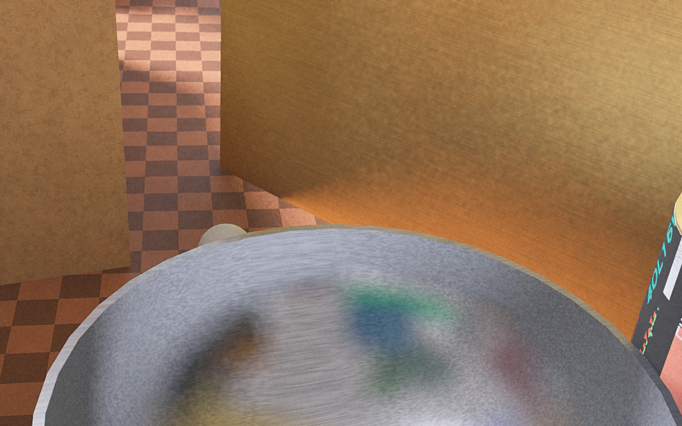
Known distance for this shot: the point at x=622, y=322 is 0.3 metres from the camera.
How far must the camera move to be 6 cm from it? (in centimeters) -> 24 cm.
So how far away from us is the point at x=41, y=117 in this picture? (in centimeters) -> About 29.2 cm.
